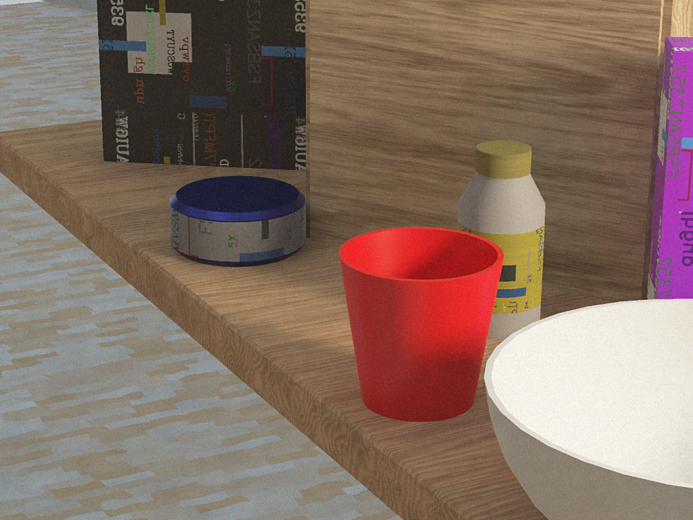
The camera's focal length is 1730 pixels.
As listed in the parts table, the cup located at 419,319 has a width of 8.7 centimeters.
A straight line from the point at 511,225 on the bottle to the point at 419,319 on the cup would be 16.6 centimeters long.
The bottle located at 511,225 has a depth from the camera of 118.8 centimeters.
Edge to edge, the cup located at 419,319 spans 8.7 centimeters.
